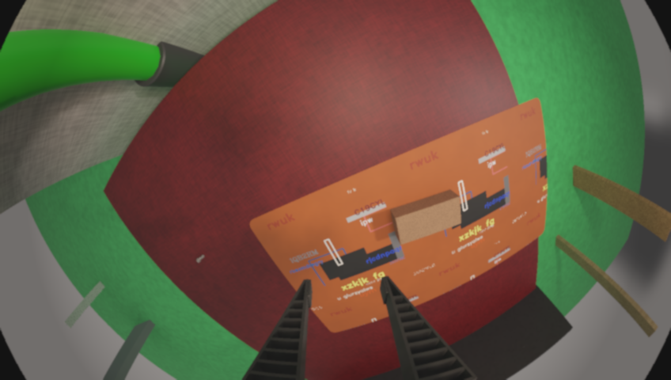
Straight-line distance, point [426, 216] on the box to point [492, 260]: 28.1 cm.
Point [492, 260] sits 43.6 cm from the camera.
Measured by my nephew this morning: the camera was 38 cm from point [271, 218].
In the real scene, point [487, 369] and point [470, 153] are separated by 65.7 cm, point to point.
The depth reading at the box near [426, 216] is 34.9 cm.
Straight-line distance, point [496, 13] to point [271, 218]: 151.8 cm.
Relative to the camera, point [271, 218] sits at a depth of 38 cm.
